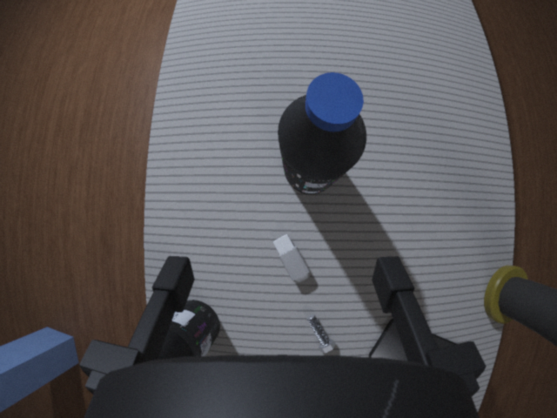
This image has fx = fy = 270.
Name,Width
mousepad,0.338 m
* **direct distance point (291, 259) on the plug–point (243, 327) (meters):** 0.114
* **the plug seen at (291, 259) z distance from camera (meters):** 0.311
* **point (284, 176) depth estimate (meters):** 0.334
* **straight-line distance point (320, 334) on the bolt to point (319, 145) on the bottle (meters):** 0.244
